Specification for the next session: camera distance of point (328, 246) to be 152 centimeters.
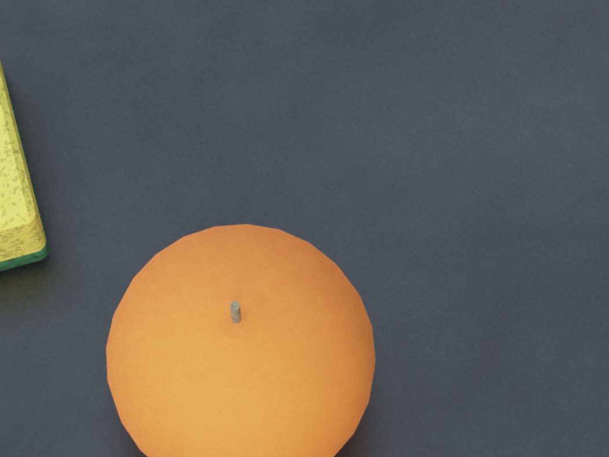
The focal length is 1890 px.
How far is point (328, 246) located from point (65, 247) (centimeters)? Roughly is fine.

About 8 centimeters.

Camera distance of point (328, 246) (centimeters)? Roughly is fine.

The depth is 55 centimeters.

